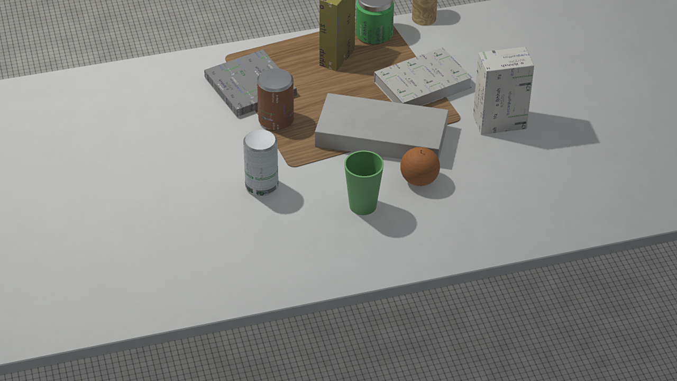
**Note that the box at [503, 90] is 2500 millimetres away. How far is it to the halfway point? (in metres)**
1.25 m

